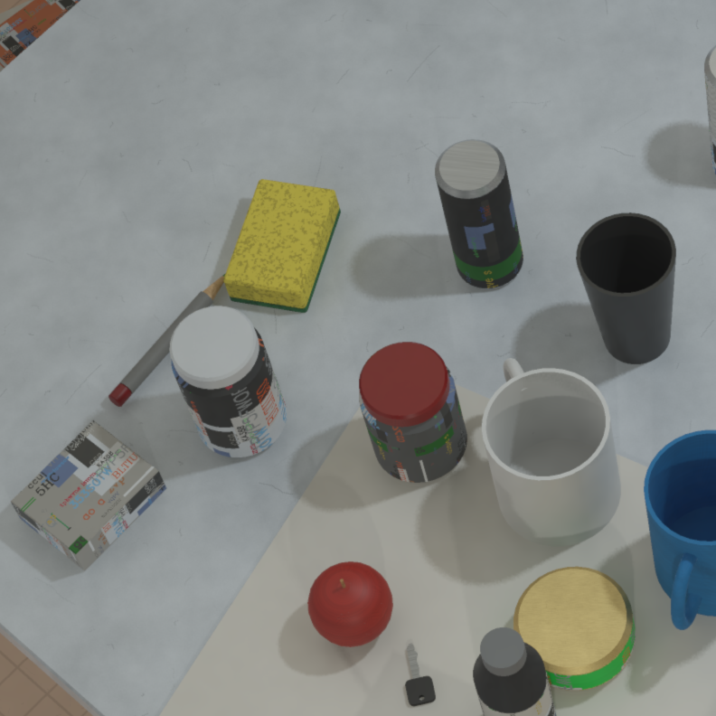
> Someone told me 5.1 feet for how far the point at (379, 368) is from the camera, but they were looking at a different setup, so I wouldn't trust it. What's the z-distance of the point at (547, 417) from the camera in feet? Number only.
6.7
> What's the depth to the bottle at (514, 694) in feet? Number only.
6.1
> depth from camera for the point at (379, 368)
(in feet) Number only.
6.6
